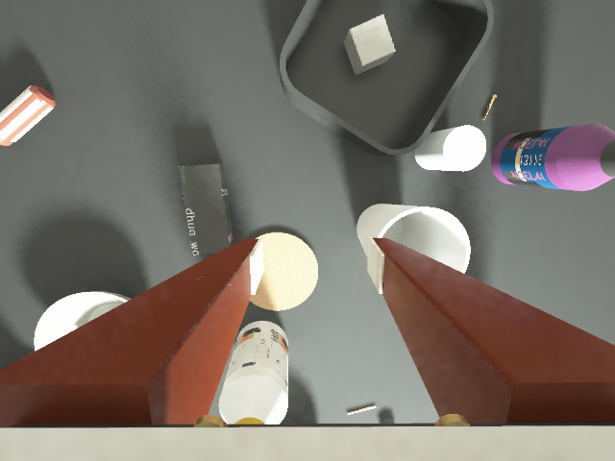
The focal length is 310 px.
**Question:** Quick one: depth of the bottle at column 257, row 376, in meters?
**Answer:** 0.274 m.

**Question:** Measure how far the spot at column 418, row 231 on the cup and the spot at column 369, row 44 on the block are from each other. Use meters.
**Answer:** 0.182 m.

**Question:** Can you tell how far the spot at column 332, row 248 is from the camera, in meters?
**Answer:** 0.356 m.

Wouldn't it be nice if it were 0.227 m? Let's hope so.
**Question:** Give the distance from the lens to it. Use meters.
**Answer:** 0.356 m.

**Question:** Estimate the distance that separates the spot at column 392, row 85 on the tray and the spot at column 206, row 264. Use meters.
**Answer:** 0.289 m.

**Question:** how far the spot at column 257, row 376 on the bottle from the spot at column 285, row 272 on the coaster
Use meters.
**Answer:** 0.116 m.

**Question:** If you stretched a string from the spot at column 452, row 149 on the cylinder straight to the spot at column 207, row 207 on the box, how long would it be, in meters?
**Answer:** 0.239 m.

